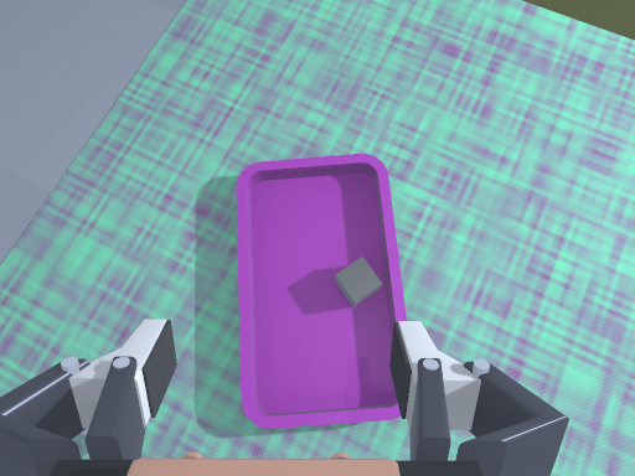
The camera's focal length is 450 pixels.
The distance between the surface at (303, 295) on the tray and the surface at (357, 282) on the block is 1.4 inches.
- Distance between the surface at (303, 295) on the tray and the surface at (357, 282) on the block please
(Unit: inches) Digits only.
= 1.4
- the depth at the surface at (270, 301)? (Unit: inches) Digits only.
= 10
